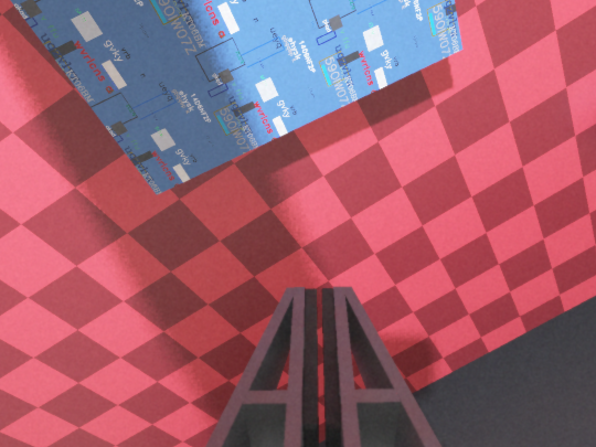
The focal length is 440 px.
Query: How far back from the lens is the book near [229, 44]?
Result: 22.4 centimeters
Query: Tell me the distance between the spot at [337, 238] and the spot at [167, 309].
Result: 14.8 centimeters
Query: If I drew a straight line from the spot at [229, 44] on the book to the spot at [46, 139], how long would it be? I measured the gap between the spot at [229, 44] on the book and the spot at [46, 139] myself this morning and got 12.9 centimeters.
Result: 12.9 centimeters
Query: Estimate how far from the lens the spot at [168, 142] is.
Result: 24.7 centimeters
